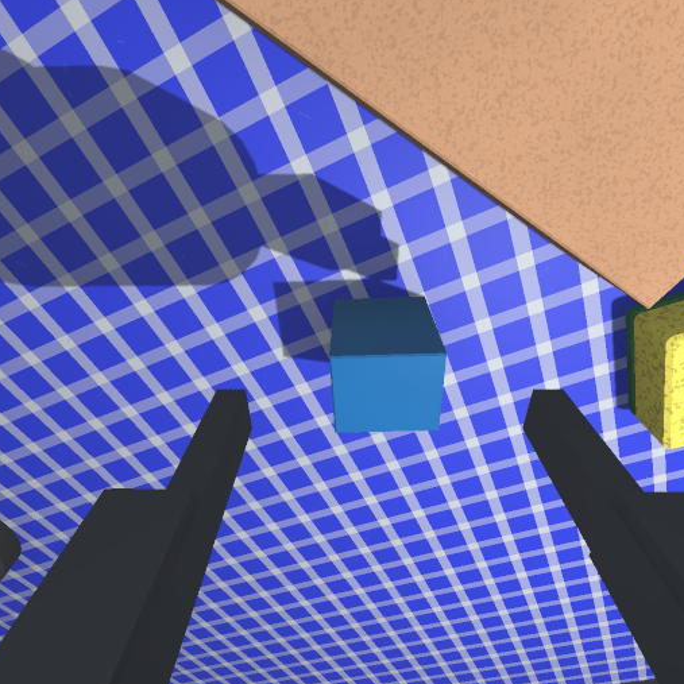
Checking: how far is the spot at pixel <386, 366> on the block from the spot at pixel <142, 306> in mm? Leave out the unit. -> 132
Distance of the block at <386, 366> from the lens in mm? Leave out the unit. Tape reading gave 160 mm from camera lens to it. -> 160
